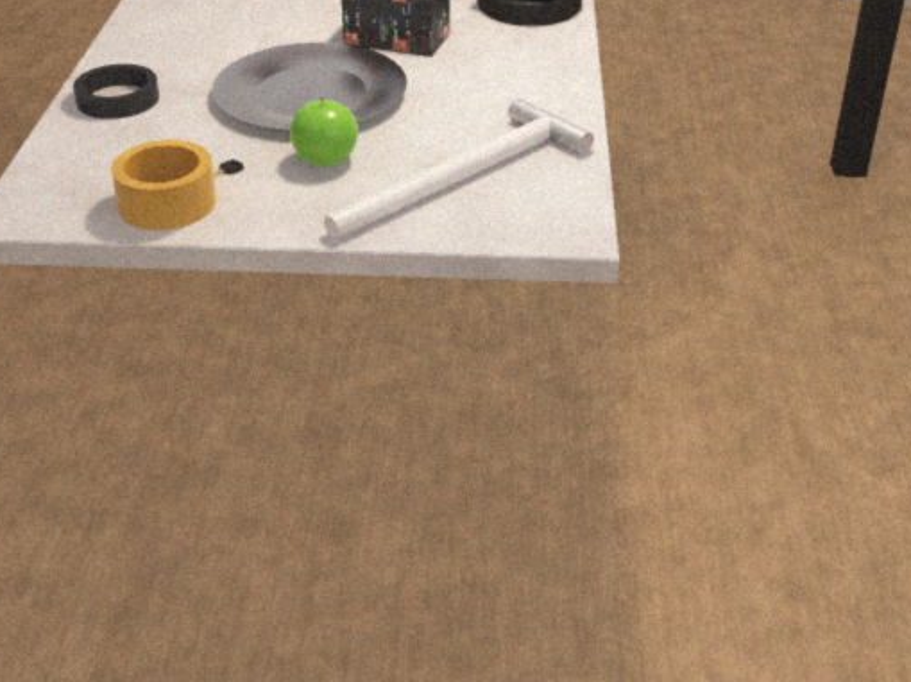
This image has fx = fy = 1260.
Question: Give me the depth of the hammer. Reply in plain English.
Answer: That's 4.4 ft.

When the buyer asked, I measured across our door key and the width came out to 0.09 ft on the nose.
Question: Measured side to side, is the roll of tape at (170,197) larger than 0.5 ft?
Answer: no

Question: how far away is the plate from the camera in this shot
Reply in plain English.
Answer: The depth is 5.1 ft.

